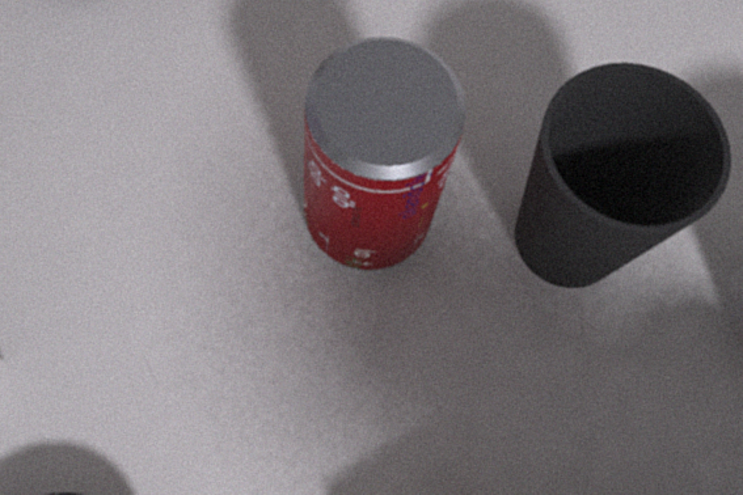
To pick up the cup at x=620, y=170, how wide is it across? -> 4.2 inches
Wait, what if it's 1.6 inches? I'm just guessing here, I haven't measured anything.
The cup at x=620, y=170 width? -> 4.2 inches
